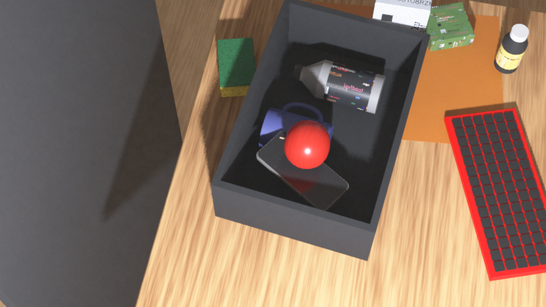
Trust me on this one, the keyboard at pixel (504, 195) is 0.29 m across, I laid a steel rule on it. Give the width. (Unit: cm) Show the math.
True size ≈ 29.0 cm (from the question)
Answer: 29.0 cm
